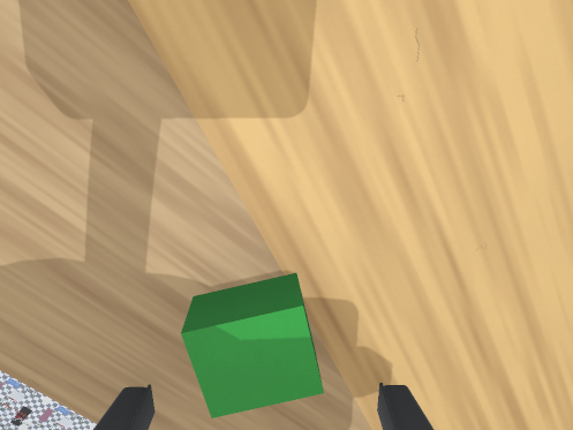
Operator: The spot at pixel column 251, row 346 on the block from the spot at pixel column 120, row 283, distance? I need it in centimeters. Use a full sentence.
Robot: The distance from the spot at pixel column 251, row 346 on the block to the spot at pixel column 120, row 283 is 4 centimetres.
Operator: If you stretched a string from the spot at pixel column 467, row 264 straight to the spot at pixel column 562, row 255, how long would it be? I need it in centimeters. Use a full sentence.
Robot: Taking depth into account, the spot at pixel column 467, row 264 and the spot at pixel column 562, row 255 are 2.6 centimetres apart.
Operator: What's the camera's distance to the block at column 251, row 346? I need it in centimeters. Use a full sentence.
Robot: The camera depth at the block at column 251, row 346 is 8.9 centimetres.
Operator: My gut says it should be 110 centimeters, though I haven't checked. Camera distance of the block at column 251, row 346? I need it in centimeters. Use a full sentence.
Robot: Relative to the camera, the block at column 251, row 346 sits at a depth of 8.9 centimetres.
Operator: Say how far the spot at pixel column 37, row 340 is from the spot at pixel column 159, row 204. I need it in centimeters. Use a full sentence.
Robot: Going straight from the spot at pixel column 37, row 340 to the spot at pixel column 159, row 204 covers 5.3 centimetres.
